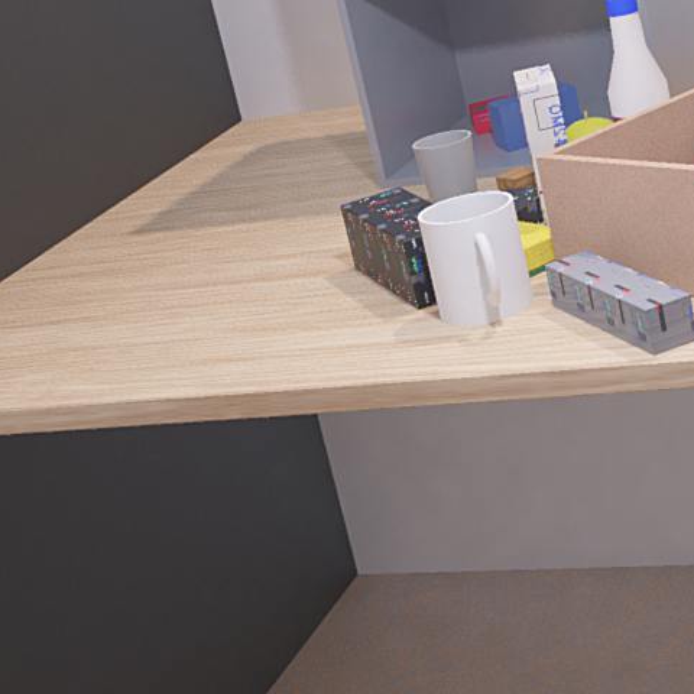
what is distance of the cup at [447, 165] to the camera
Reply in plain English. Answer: The z-distance from the camera to the cup at [447, 165] is 2.06 m.
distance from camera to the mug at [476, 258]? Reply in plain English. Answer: The distance from the camera to the mug at [476, 258] is 1.77 m.
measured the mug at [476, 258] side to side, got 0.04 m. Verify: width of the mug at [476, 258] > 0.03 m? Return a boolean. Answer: true
